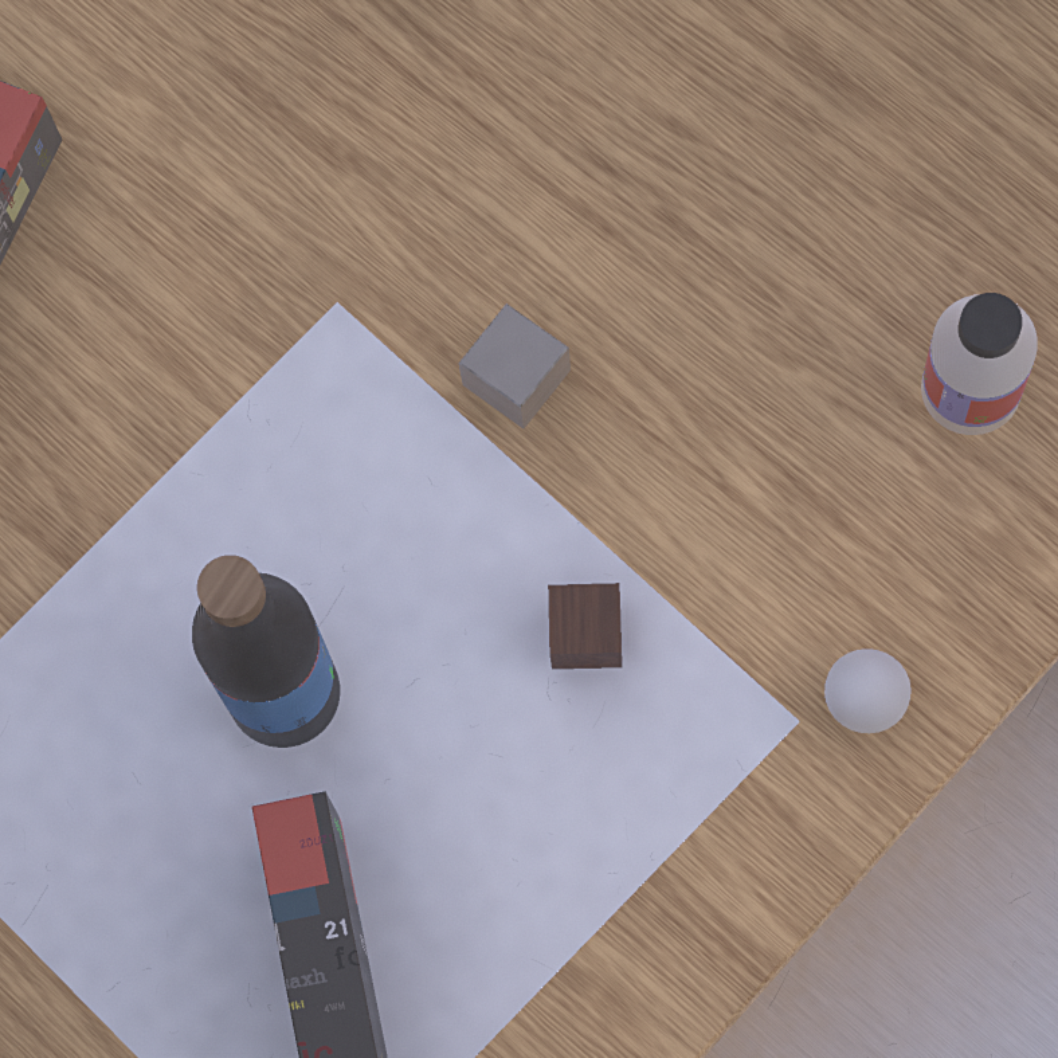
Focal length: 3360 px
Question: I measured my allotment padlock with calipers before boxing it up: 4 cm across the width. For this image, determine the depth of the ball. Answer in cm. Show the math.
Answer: Real size ≈ 4.2 cm
Opposite edges: (827, 677), (907, 704)
Size in pixels = √((907 - 827)² + (704 - 677)²) = 84 px
Distance = focal length · real size / size in pixels = 3360 · 4.2 / 84 = 168.0 cm
